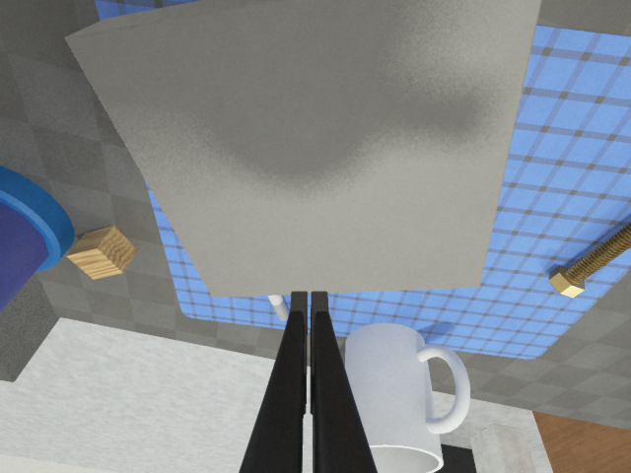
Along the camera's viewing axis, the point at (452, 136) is 0.16 metres out.
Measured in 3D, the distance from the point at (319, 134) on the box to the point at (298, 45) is 0.04 metres.
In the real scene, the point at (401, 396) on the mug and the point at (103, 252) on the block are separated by 0.24 metres, point to point.
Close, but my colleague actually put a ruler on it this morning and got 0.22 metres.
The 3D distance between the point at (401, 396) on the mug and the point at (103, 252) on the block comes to 0.22 metres.
